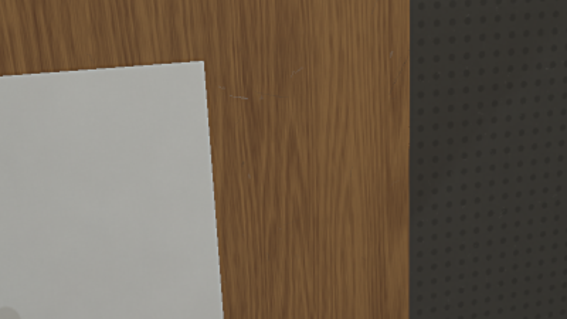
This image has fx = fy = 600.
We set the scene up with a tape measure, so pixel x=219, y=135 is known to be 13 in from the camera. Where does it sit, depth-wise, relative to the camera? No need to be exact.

13 in

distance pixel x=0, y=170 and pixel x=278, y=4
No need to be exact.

7 in

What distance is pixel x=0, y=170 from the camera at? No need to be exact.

12 in

